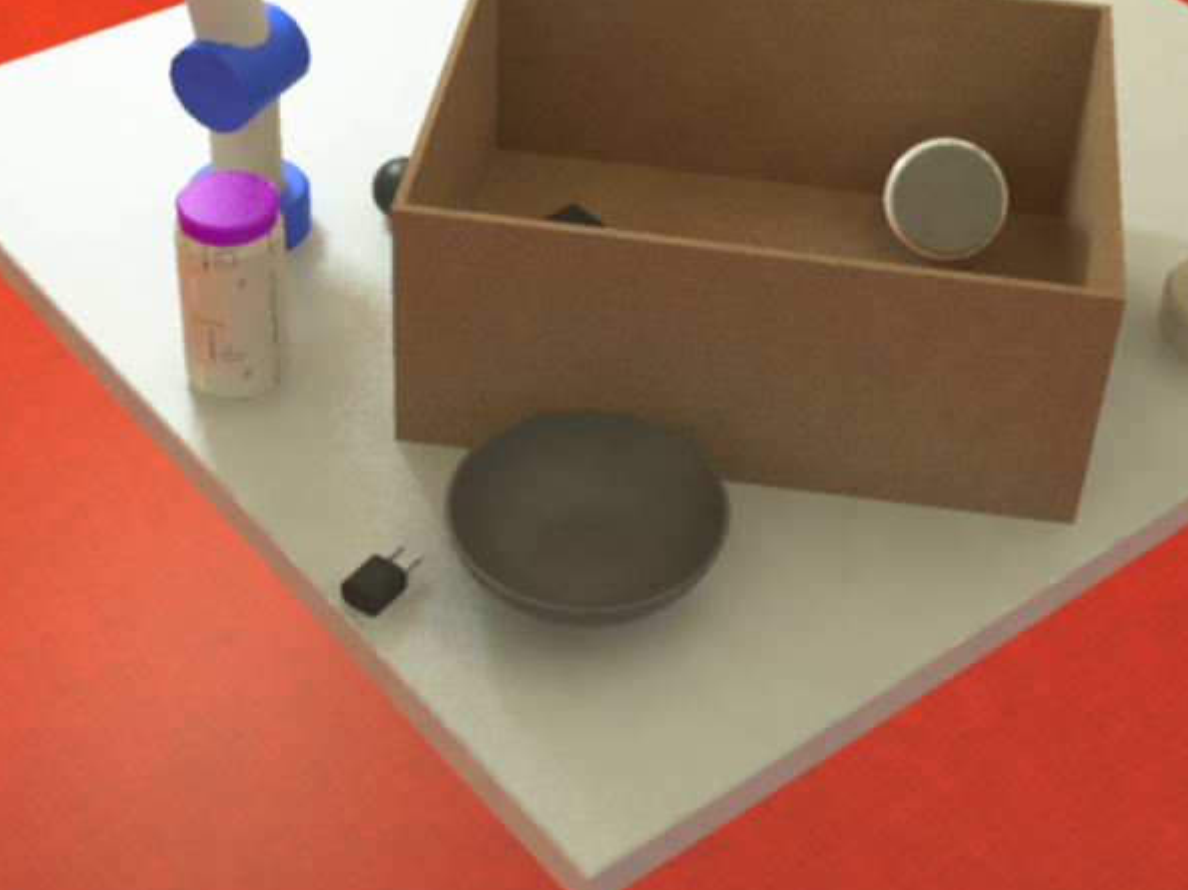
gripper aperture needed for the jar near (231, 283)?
about 0.06 m

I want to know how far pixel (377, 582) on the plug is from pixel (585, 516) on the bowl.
about 0.13 m

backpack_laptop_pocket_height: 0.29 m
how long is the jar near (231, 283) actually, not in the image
about 0.14 m

